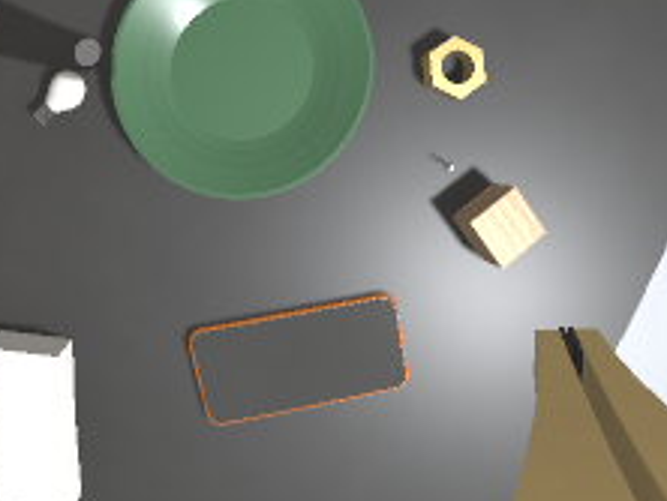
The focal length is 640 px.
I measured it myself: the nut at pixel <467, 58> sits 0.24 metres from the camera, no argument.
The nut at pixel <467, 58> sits 0.24 metres from the camera.
